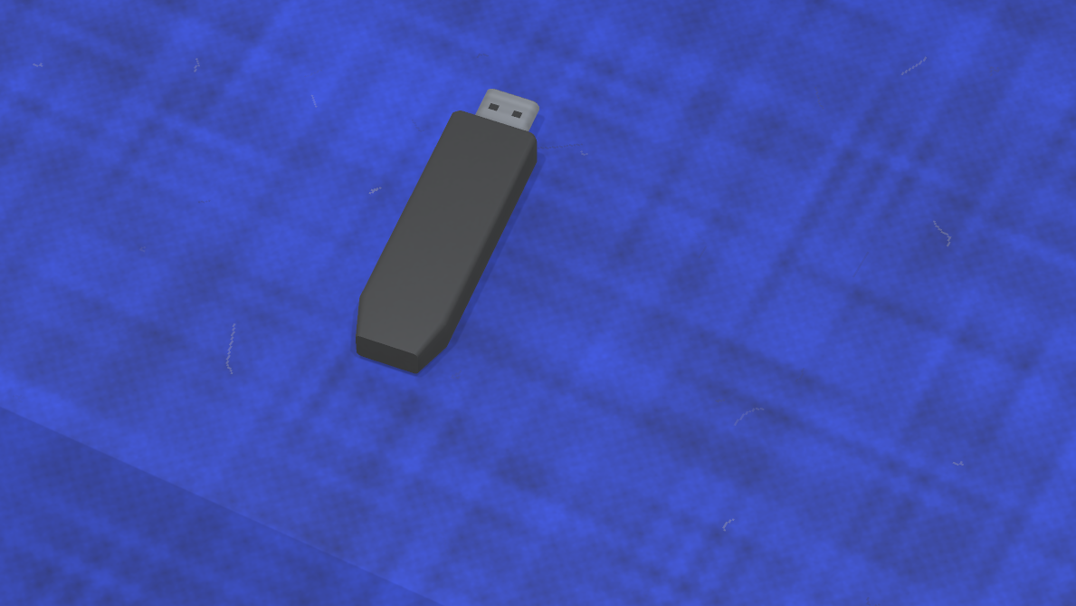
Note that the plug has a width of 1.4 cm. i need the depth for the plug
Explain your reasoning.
Real span = 1.4 cm, as given
Edge pixels: (405, 208), (493, 251)
Apparent span = sqrt((493 - 405)^2 + (251 - 208)^2) = 98 px
Focal length ≈ 4580 px
Depth = focal length * real span / apparent span = 4580 * 1.4 / 98 = 65.4 cm
